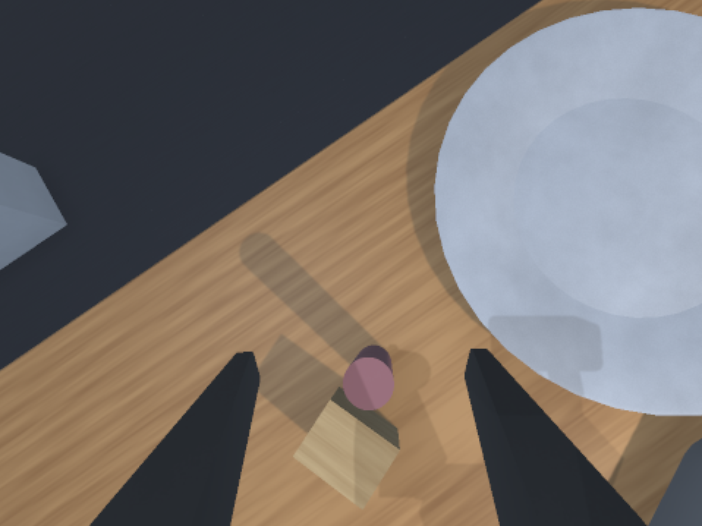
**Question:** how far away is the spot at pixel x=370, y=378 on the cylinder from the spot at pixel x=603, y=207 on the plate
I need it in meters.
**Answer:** 0.197m

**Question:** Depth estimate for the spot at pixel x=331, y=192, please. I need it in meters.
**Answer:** 0.267m

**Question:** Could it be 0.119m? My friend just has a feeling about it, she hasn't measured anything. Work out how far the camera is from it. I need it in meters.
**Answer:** 0.267m

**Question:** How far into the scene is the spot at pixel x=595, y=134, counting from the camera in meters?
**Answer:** 0.251m

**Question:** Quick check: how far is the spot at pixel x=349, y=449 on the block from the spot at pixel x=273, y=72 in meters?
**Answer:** 1.139m

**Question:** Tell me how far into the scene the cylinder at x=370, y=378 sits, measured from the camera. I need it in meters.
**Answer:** 0.169m

